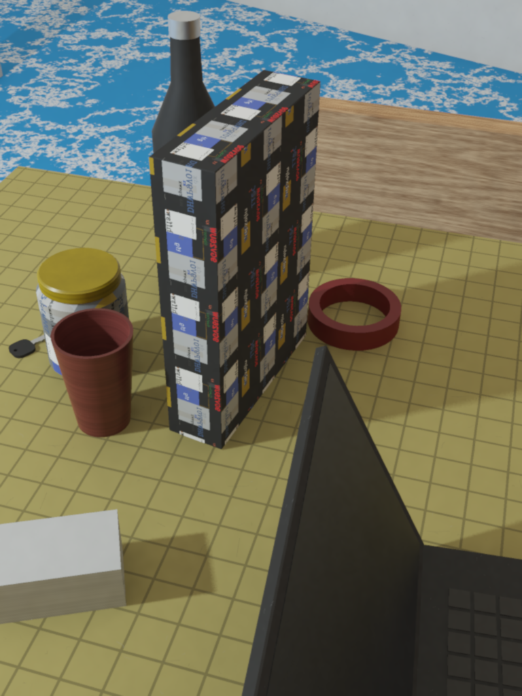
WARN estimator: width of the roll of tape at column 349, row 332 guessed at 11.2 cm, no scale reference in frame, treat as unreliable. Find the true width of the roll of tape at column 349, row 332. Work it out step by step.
Depth ~ 91.1 cm
Edge pixels: (307, 311), (400, 317)
Size in the image = sqrt((400 - 307)**2 + (317 - 311)**2) = 93 px
Focal length ~ 860 px
True size = depth * size in the image / focal length = 91.1 * 93 / 860 = 9.9 cm
